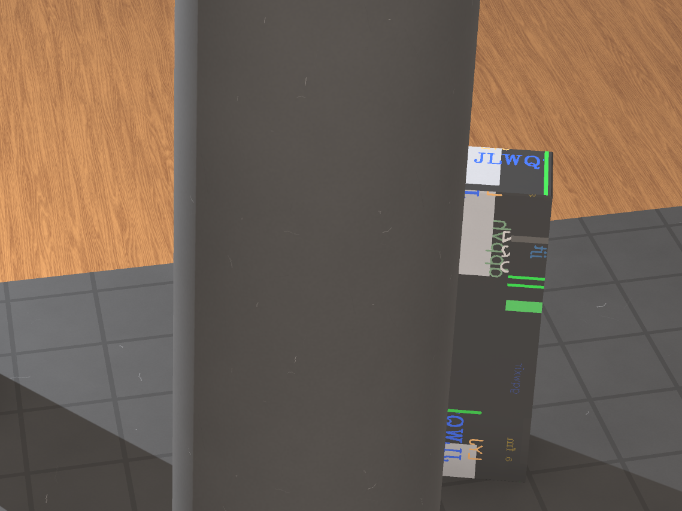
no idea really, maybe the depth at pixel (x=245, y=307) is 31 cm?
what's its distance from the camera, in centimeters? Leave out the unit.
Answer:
40.6
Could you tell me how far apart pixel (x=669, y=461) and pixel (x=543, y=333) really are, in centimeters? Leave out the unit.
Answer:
11.7
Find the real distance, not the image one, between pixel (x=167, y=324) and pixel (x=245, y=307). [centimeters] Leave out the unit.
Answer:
60.4
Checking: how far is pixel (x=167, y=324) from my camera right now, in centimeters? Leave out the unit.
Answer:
100.5
